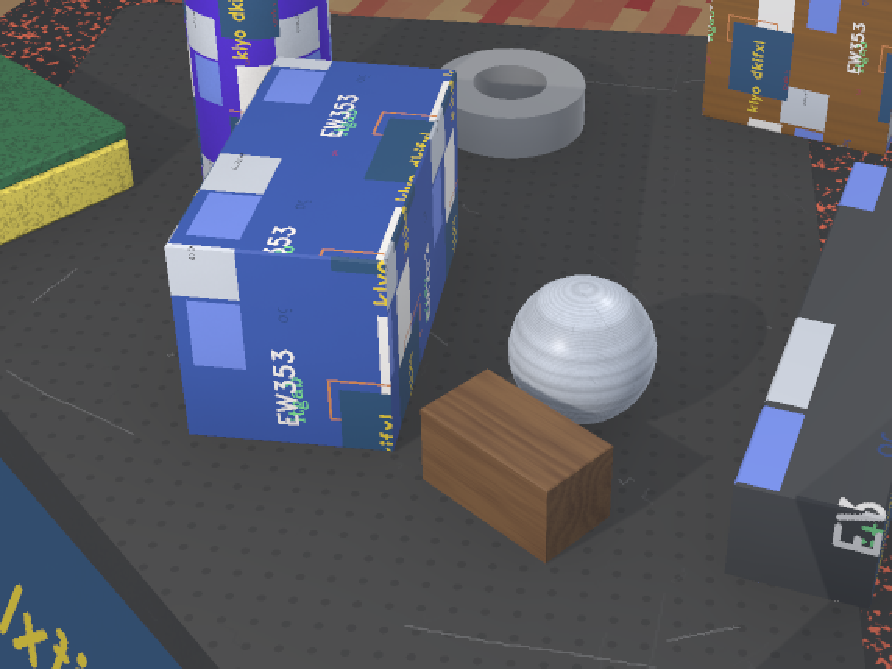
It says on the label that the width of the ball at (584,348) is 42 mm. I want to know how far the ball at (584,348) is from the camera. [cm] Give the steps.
Actual size ≈ 4.2 cm, as given
Edge pixels: (521, 307), (647, 384)
Apparent size = √((647 - 521)² + (384 - 307)²) = 148 px
Focal length ≈ 1610 px
Distance = focal length · actual size / apparent size = 1610 · 4.2 / 148 = 45.7 cm
